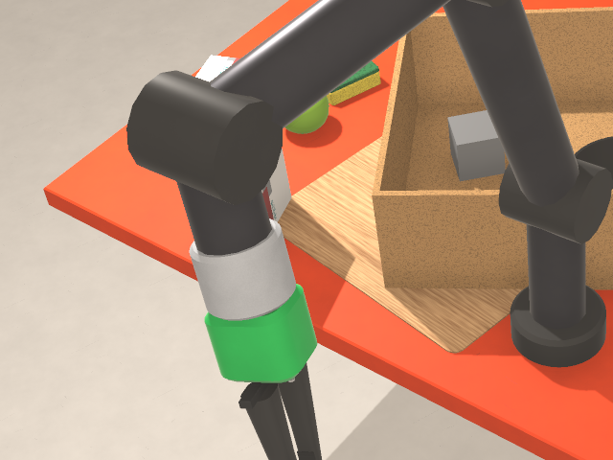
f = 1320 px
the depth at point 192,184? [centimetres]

79.9

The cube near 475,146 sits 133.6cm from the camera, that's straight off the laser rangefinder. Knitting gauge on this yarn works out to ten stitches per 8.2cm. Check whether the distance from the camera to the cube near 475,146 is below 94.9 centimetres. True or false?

False.

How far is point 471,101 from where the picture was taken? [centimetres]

145.8

